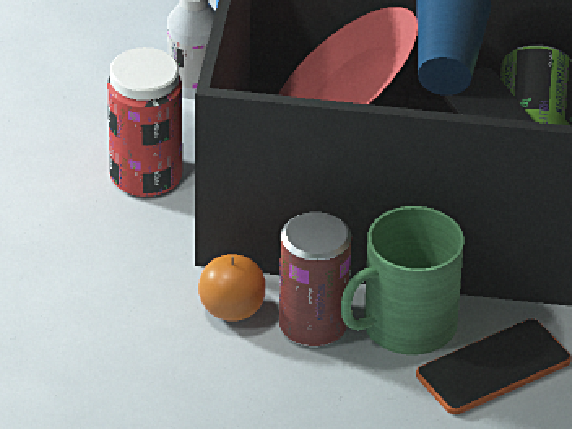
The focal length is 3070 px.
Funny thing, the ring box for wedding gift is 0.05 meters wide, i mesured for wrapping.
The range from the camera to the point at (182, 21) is 3.17 meters.
